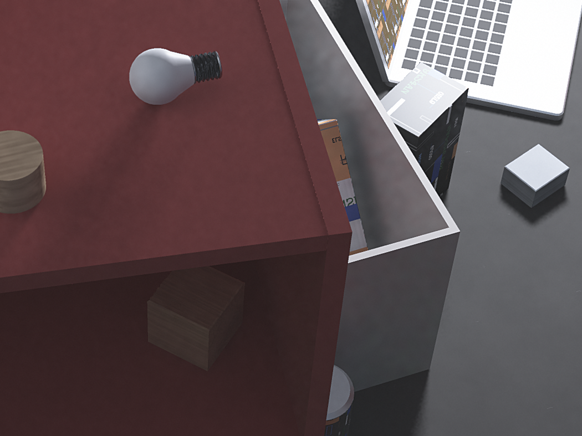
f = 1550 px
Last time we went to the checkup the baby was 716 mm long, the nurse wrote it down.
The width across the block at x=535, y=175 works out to 64 mm.
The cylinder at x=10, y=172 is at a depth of 837 mm.
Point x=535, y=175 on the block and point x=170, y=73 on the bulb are 927 mm apart.
